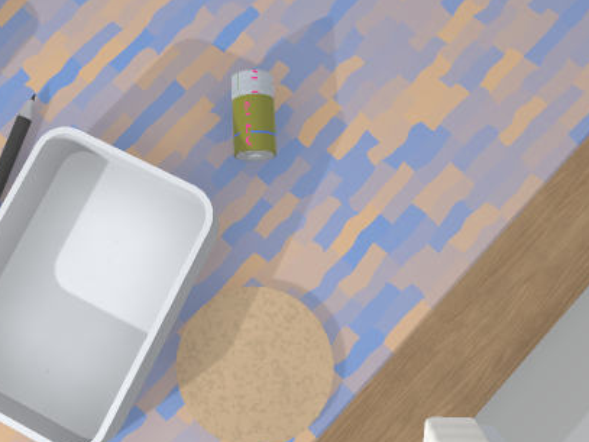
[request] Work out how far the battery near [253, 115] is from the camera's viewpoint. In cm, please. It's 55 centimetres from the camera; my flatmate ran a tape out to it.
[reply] 55 centimetres
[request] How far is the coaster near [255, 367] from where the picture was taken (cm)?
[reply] About 54.6 centimetres
